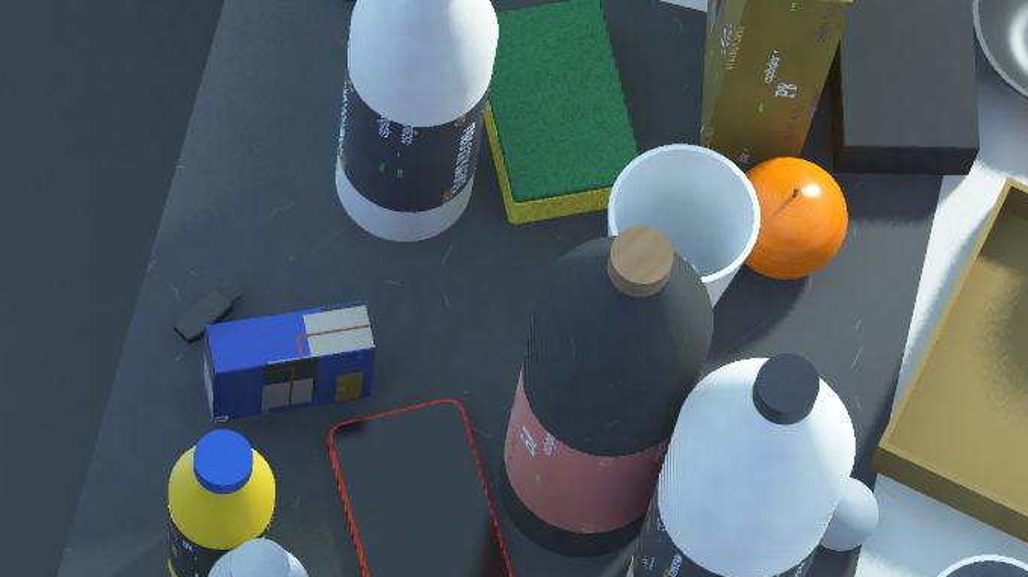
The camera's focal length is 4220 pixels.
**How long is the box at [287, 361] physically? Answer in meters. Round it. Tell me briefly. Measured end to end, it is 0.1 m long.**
0.1 m end to end.

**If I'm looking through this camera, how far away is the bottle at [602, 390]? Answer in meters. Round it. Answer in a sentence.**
The camera is 2.2 m from the bottle at [602, 390].

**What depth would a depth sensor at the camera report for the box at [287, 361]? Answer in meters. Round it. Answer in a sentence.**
That's 2.4 m.

